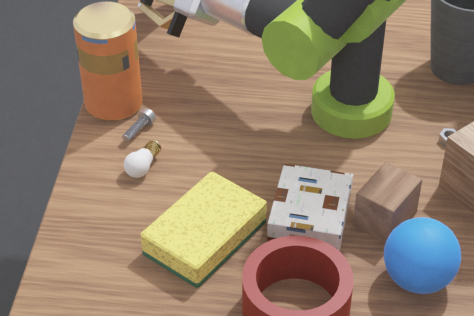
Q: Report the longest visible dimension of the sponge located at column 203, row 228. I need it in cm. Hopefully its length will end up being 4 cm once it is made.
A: 11.4 cm
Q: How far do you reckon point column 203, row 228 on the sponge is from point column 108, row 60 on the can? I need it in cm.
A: 22.4 cm
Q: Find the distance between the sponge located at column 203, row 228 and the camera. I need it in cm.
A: 99.4 cm
